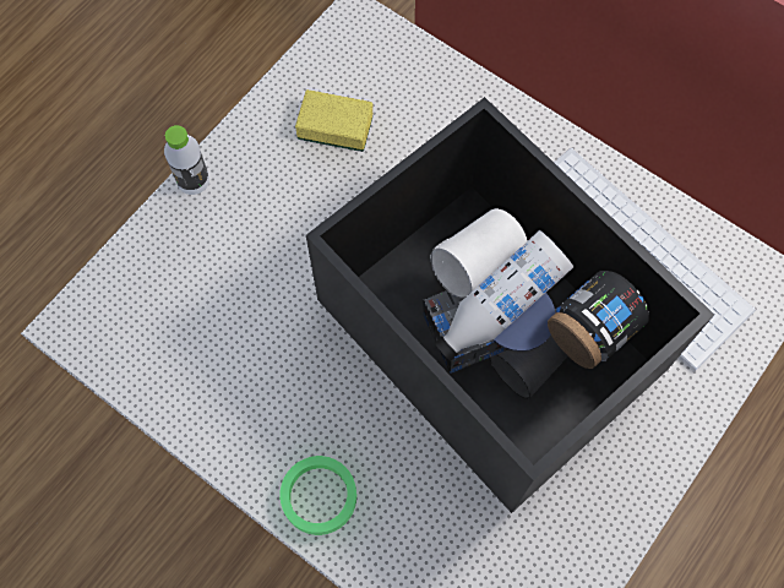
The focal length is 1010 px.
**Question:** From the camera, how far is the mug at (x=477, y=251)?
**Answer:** ~4ft

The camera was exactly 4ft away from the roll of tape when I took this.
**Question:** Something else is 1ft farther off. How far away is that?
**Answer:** 5ft

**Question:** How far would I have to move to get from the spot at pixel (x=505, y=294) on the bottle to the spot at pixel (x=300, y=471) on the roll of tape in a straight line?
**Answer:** ~1ft

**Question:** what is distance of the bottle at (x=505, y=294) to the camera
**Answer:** ~4ft

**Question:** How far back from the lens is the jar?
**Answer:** ~4ft

